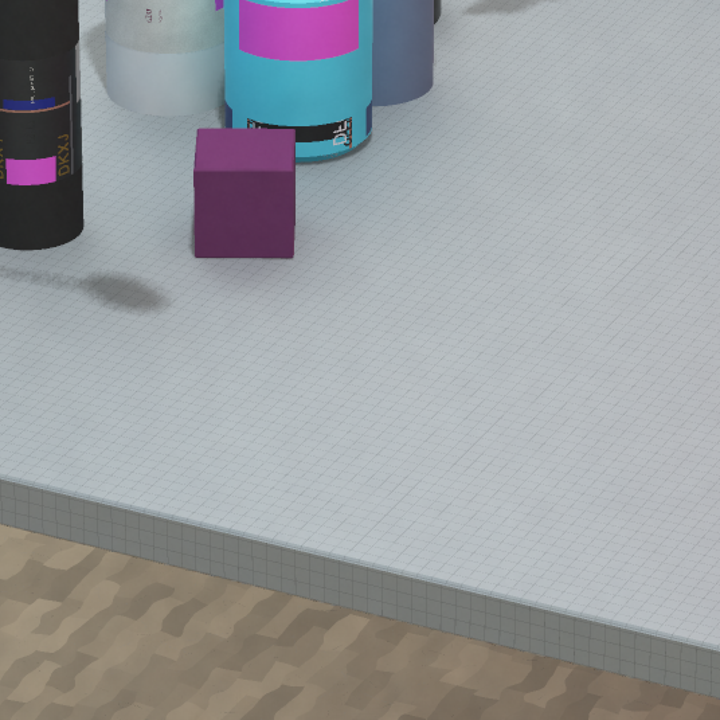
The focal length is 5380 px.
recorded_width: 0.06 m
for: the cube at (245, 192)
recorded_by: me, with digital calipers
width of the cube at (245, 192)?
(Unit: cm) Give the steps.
Physical size = 6.0 cm, as given
No estimate is needed, so the answer is 6.0 cm.
